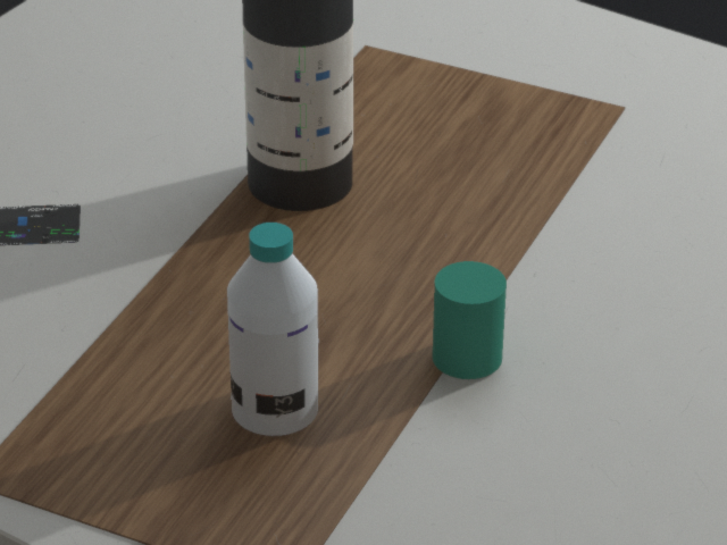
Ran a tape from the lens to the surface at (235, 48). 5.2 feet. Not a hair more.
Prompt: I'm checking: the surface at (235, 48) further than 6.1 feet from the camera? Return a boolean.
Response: False

